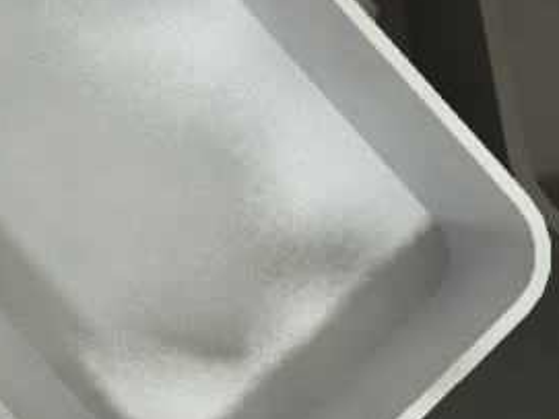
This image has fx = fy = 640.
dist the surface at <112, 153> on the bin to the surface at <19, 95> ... 0.03 m
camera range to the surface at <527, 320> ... 0.22 m
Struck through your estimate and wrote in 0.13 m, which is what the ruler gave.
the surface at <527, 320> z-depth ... 0.13 m
